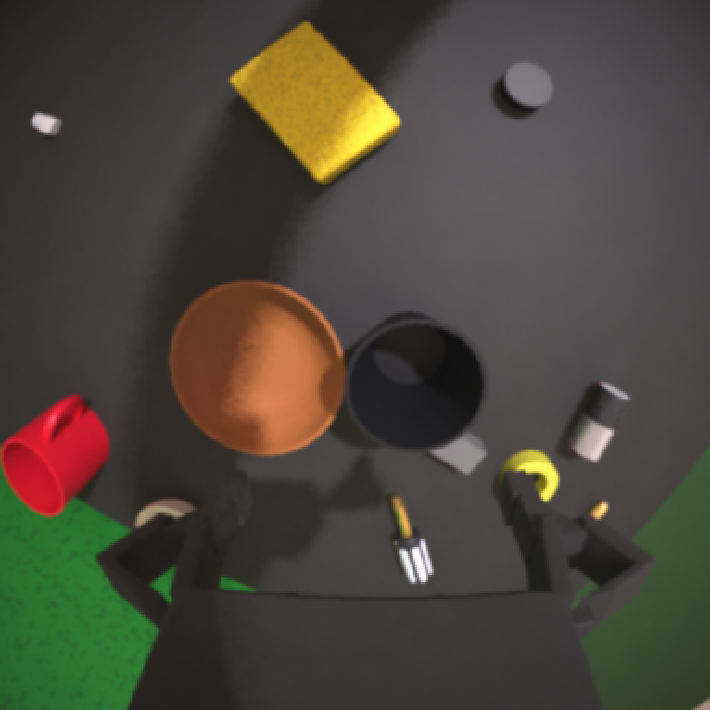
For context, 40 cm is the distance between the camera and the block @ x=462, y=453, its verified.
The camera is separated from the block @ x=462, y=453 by 40 cm.
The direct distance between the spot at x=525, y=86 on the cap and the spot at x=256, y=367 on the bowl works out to 37.1 cm.
